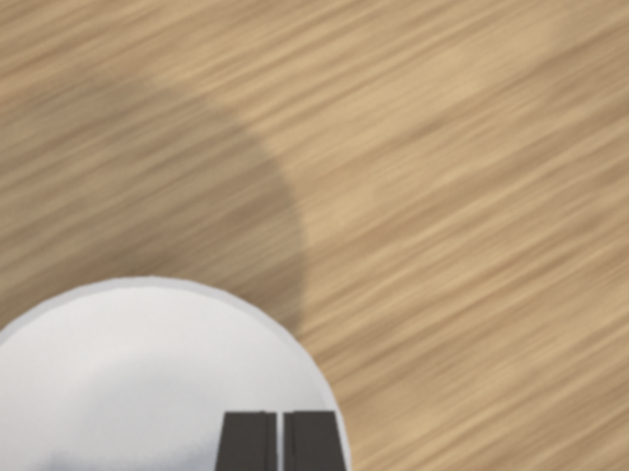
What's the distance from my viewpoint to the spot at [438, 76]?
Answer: 22.7 centimeters
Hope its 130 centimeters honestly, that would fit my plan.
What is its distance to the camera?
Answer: 22.7 centimeters
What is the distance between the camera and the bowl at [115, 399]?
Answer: 20 centimeters
